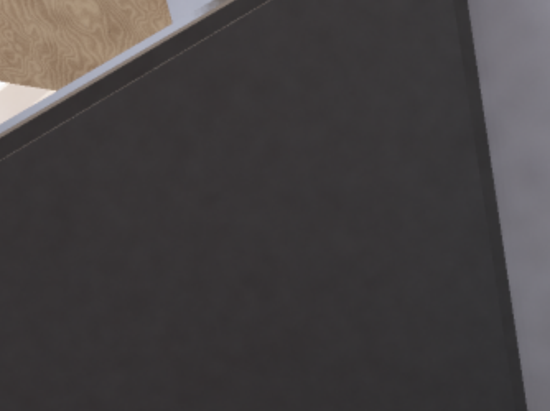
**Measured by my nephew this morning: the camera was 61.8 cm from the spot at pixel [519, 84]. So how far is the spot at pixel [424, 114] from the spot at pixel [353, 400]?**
11.7 cm

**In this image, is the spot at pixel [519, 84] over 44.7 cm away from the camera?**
yes

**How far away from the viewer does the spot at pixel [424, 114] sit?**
60.7 cm

